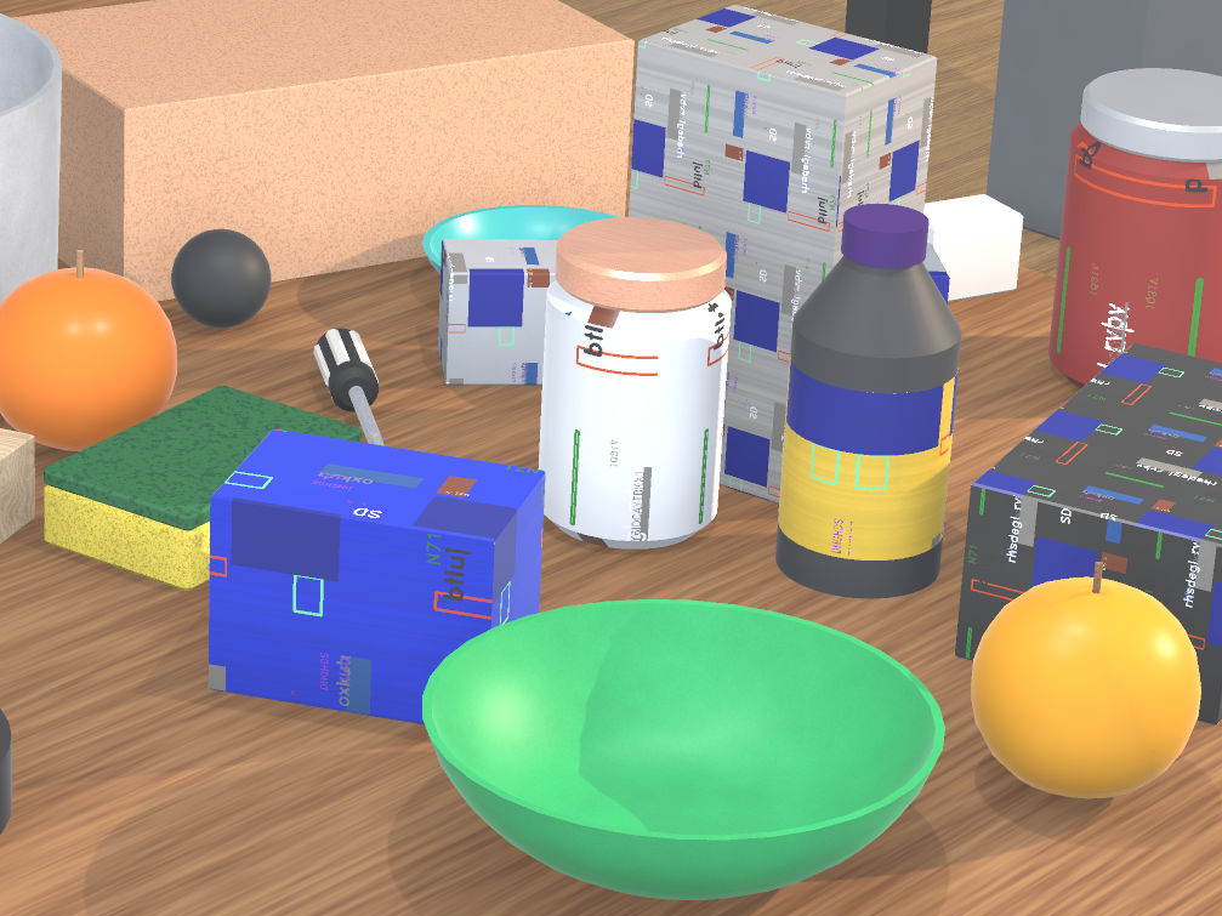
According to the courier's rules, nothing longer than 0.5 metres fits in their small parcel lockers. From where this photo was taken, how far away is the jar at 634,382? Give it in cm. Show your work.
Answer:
Actual size: about 6.5 cm
Edges: (543, 377), (725, 389)
Apparent size = sqrt((725 - 543)^2 + (389 - 377)^2) = 182 px
Focal length: about 3960 px
Depth = focal length * actual size / apparent size = 3960 * 6.5 / 182 = 141.4 cm
